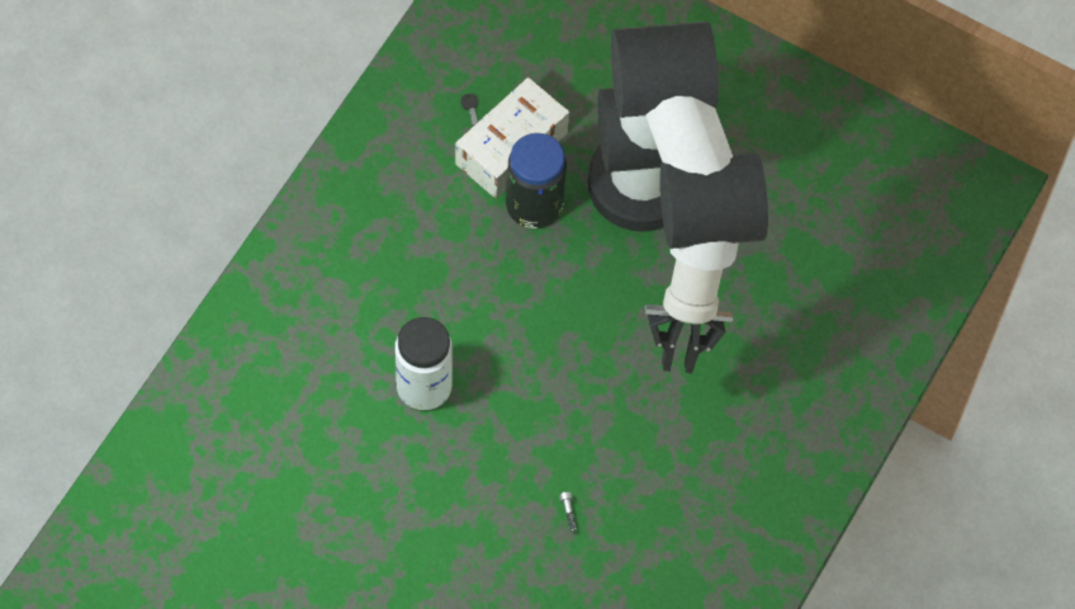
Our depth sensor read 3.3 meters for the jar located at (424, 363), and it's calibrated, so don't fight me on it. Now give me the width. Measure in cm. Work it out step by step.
Distance = 330.0 cm, as given
Edge pixels: (396, 363), (451, 363)
Apparent span = 451 − 396 = 55 px
Focal length ≈ 2980 px
True span = distance × apparent span ÷ focal length = 330.0 × 55 ÷ 2980 = 6.1 cm
